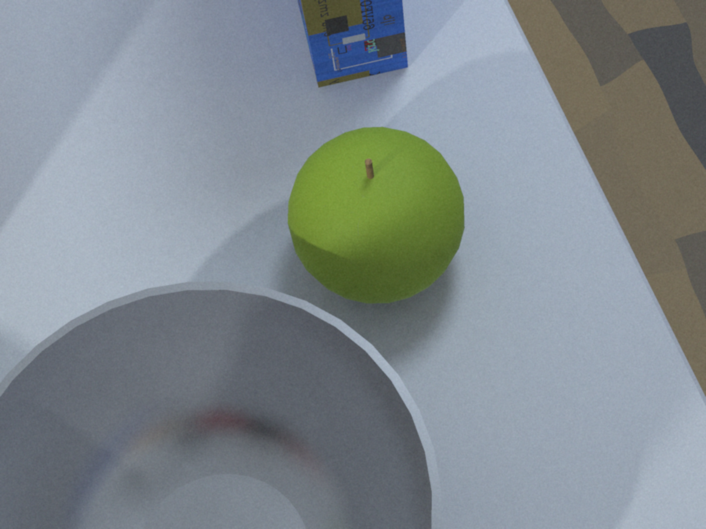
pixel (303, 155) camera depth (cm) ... 58.2
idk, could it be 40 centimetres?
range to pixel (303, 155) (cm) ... 58.2
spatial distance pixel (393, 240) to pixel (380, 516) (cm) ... 9.5
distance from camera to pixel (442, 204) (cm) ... 51.2
